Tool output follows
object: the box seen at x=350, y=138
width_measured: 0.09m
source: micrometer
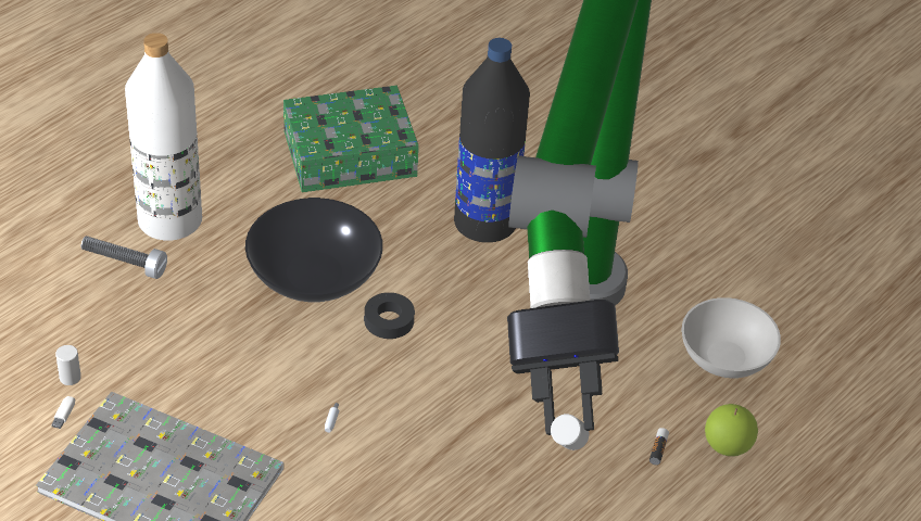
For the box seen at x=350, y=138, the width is 0.09m.
